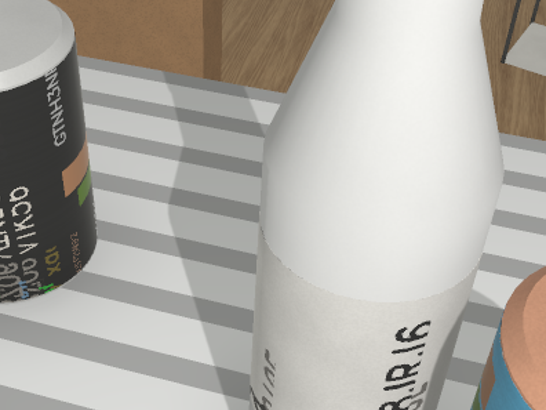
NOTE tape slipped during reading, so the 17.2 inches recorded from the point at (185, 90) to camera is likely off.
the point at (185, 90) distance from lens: 18.8 inches
